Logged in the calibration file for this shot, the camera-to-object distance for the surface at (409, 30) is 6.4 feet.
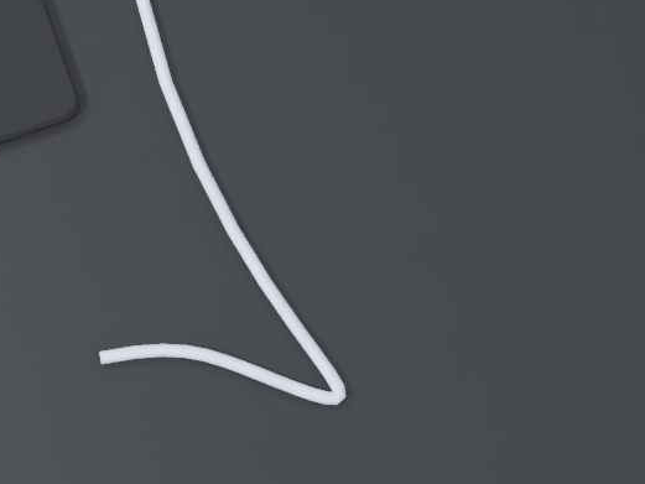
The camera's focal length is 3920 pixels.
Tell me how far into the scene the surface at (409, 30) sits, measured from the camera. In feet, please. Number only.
6.4
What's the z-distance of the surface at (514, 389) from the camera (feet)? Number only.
6.3
